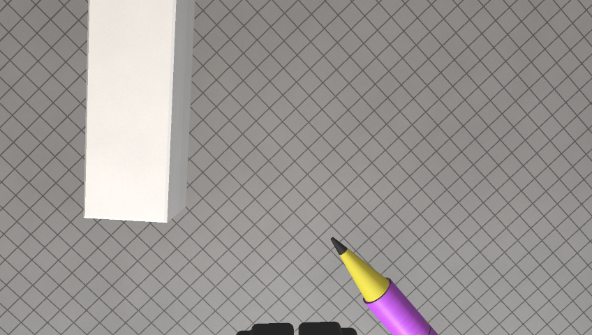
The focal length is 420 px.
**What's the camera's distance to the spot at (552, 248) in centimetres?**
about 22.1cm

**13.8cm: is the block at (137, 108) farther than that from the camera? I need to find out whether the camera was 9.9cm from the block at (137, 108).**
yes

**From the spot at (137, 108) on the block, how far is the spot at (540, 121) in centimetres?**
about 19.5cm

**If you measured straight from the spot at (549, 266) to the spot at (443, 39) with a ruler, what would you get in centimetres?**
about 13.2cm

